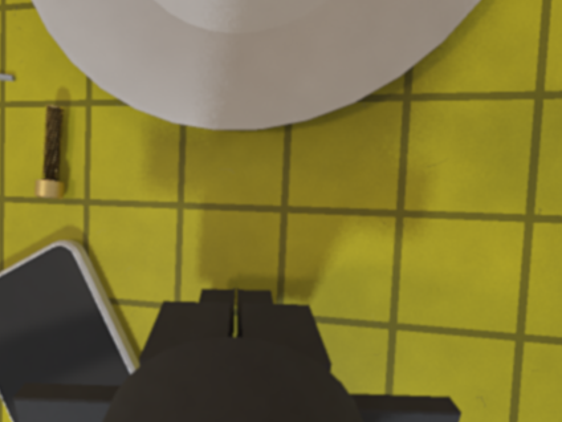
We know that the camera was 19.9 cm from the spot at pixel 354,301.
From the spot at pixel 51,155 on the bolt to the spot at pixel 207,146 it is 9.9 cm.
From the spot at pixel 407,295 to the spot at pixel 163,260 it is 14.6 cm.
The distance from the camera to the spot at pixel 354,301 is 19.9 cm.
